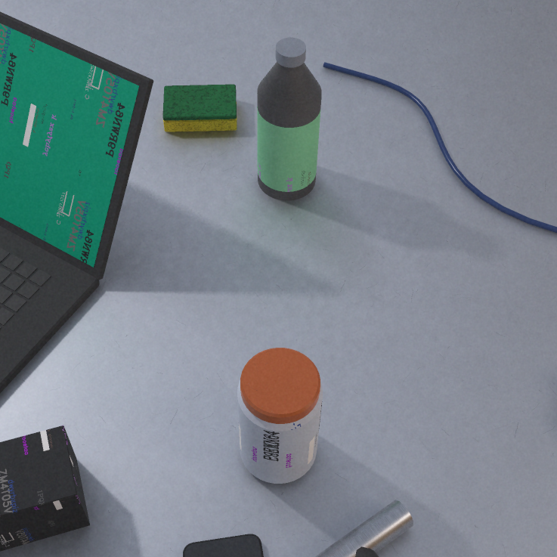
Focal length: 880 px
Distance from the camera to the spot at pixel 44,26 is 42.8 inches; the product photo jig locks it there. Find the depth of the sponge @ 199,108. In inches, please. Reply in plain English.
38.2 inches.
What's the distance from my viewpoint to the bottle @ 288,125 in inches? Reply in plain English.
33 inches from the camera.
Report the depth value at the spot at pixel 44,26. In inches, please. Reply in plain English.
The depth is 42.8 inches.
